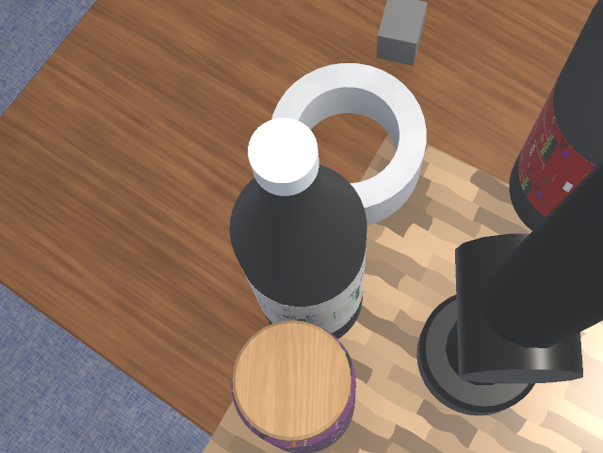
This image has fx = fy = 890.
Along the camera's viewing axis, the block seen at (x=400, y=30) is 686mm out.
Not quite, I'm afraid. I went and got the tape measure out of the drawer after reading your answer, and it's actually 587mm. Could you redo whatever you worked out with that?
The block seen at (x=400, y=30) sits 587mm from the camera.
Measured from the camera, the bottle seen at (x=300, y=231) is 375mm away.
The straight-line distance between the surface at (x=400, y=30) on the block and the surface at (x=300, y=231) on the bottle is 258mm.
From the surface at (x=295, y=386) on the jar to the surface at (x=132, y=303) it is 174mm.
